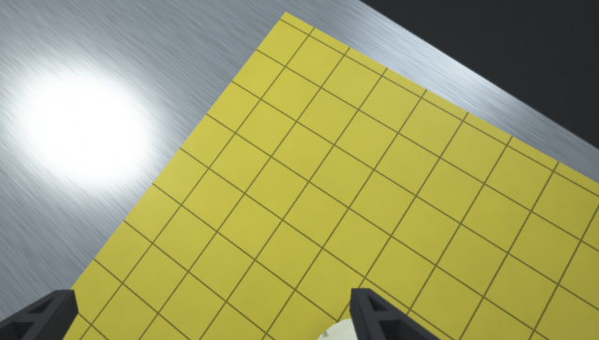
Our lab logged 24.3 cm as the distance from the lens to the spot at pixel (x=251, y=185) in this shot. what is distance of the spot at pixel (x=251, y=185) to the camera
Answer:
You said it's 24.3 cm.
